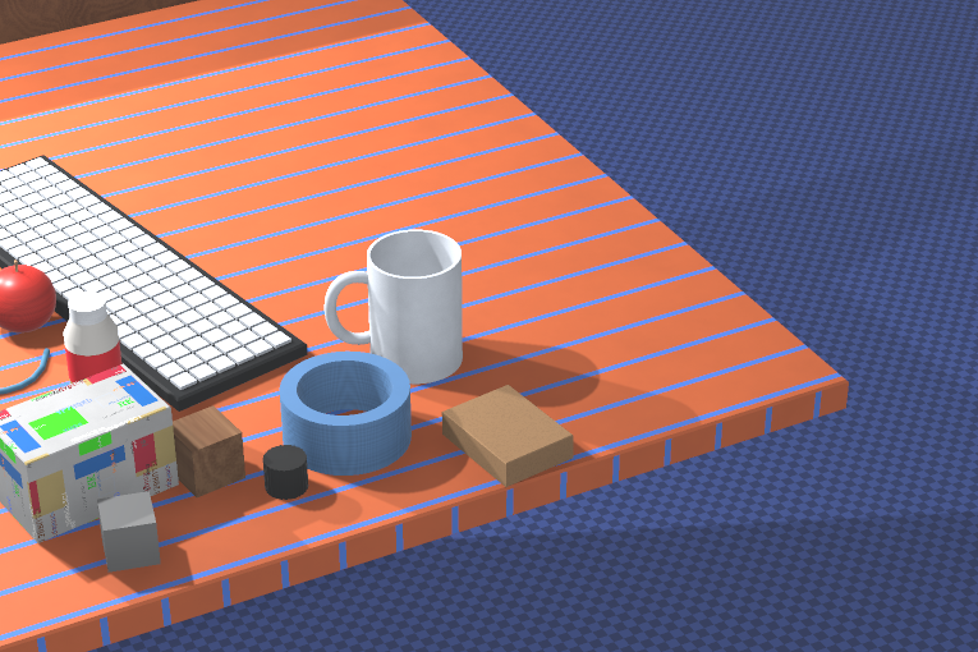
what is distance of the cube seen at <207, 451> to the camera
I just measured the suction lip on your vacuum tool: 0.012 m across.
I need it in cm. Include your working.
Actual span ≈ 5.3 cm
Edges: (177, 462), (241, 437)
Apparent span = sqrt((241 - 177)^2 + (462 - 437)^2) = 69 px
Focal length ≈ 2200 px
Distance from the camera = focal length * actual span / apparent span = 2200 * 5.3 / 69 = 169.0 cm
